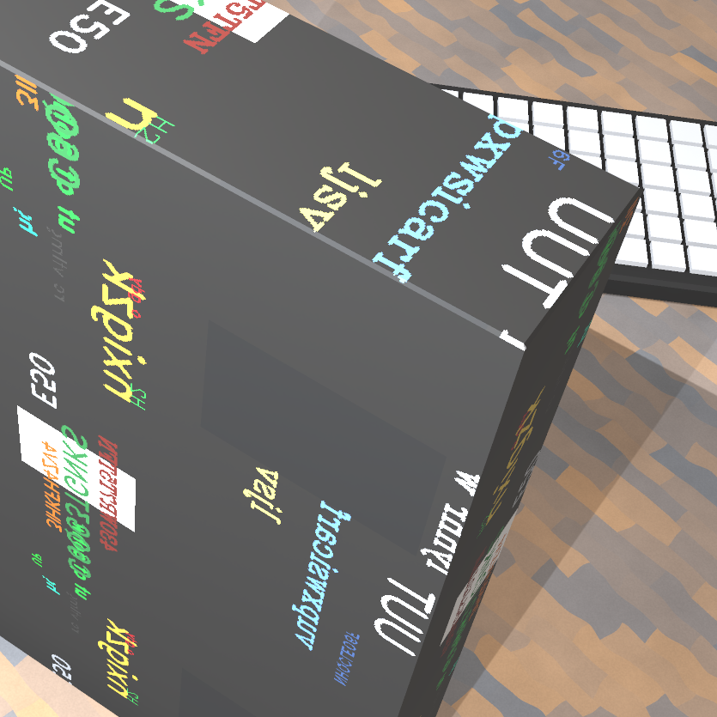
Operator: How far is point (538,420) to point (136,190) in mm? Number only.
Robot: 115
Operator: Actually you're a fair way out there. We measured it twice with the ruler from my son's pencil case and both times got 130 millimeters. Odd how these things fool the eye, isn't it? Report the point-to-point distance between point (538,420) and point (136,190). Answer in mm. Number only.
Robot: 130
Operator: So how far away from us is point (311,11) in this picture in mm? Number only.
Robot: 915
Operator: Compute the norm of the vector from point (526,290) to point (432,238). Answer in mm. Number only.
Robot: 26
